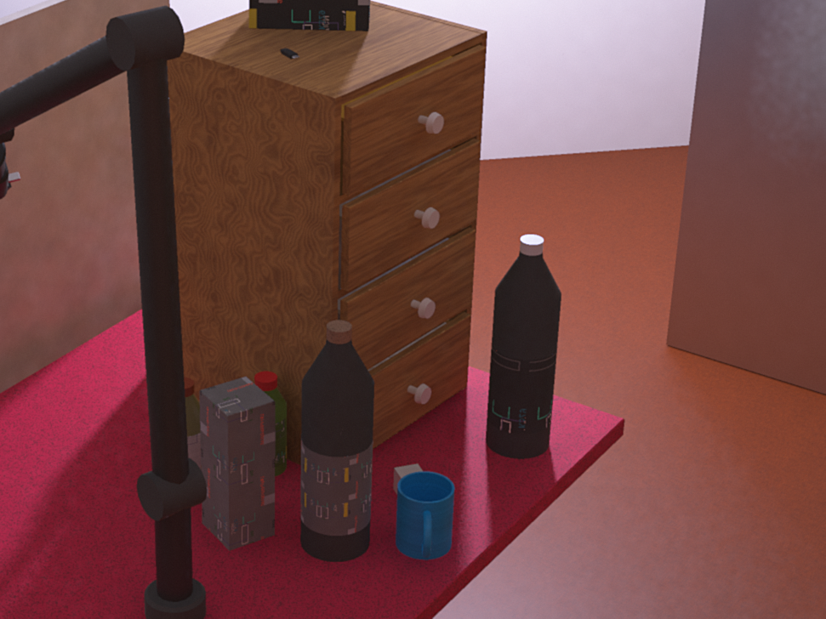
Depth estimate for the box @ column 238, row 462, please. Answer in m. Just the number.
2.22
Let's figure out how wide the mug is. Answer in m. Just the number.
0.07
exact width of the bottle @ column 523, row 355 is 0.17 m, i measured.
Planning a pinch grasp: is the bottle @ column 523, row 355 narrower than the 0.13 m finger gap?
no
